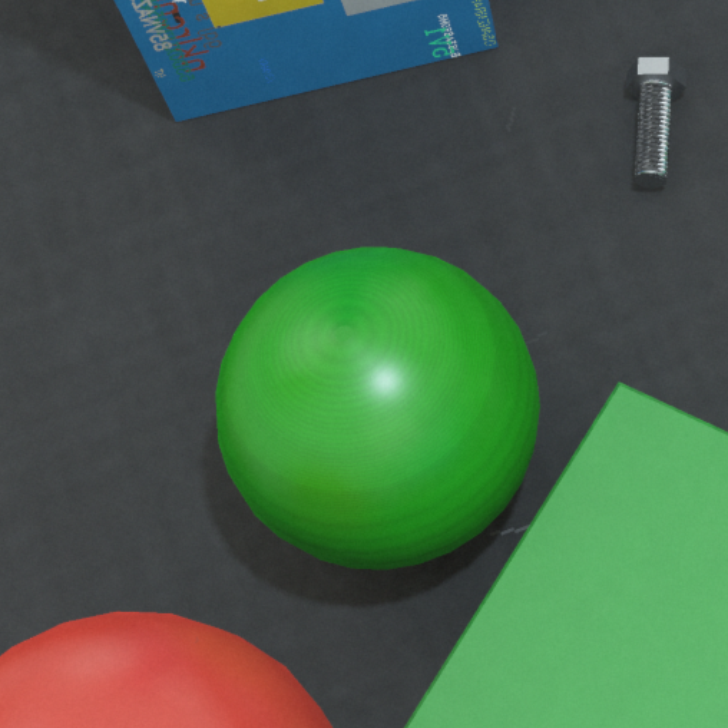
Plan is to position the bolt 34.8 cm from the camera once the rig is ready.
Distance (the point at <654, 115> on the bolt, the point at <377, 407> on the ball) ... 9.3 cm
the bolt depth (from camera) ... 50 cm
